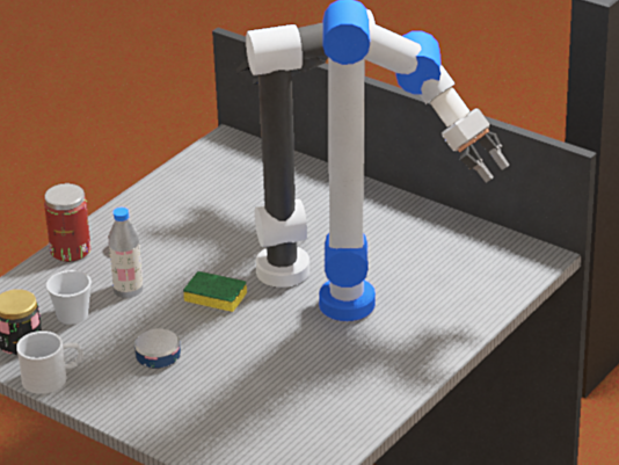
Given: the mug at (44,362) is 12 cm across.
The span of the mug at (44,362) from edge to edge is 12 cm.
